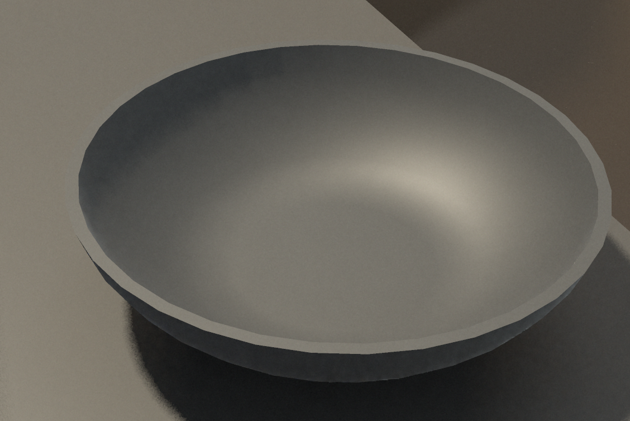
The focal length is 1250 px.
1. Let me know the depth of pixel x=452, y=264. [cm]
30.5 cm
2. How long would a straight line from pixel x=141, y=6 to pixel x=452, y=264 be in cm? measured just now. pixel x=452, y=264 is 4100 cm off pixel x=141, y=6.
It looks closer to 16.7 cm, so I'd double-check that 4100 cm.
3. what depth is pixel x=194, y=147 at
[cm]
32.4 cm
